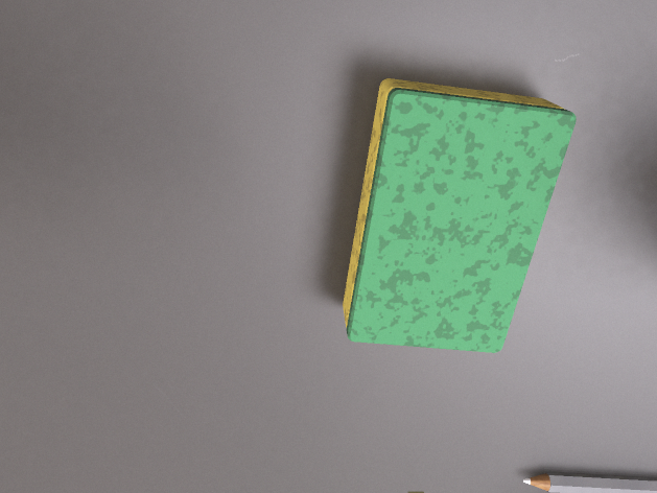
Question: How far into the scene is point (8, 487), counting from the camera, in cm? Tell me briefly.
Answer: The distance between the lens and point (8, 487) is 27 cm.

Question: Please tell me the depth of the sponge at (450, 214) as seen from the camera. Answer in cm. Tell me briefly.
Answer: Relative to the camera, the sponge at (450, 214) sits at a depth of 19.3 cm.

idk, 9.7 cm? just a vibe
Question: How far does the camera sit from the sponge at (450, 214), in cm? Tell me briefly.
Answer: The range from the camera to the sponge at (450, 214) is 19.3 cm.

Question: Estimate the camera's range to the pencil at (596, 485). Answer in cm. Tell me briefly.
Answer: Measured from the camera, the pencil at (596, 485) is 28.1 cm away.

